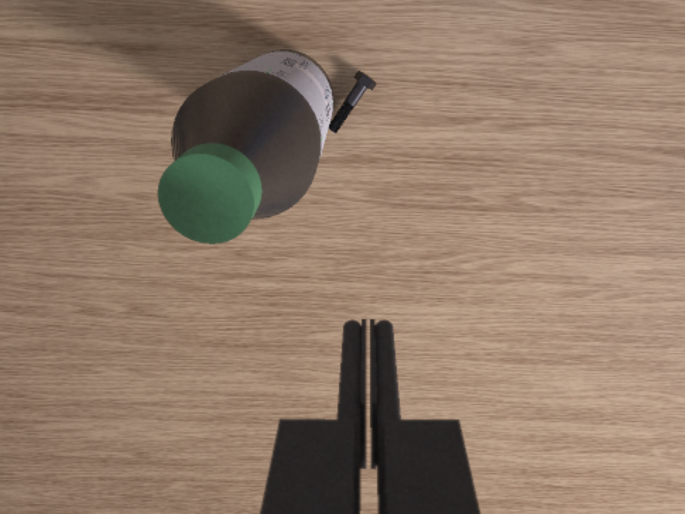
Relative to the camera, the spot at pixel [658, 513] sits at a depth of 493 millimeters.
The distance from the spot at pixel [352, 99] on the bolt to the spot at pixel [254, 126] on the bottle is 151 millimeters.
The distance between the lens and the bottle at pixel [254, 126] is 180 millimeters.
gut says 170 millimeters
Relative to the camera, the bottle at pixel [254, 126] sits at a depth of 180 millimeters.
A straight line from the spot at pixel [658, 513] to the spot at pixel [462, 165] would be 411 millimeters long.
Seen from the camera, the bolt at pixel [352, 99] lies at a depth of 317 millimeters.
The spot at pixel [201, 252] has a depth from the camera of 381 millimeters.
